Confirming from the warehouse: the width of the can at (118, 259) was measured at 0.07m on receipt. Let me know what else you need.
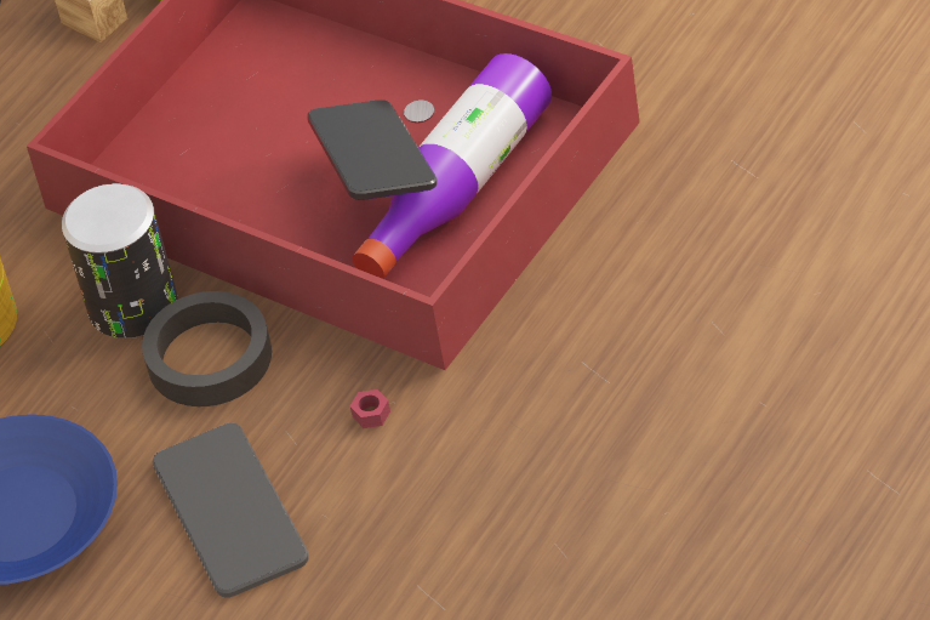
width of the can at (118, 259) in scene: 0.07m.
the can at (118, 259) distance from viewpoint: 2.43m.
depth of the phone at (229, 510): 2.34m.
